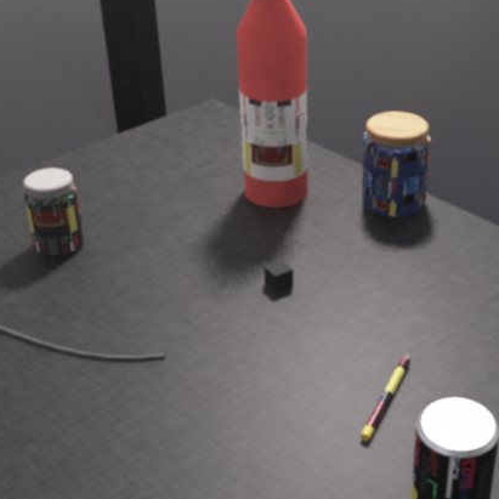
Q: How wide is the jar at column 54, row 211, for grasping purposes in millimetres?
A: About 57 mm
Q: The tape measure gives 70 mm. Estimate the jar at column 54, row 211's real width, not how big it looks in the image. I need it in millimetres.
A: 70 mm
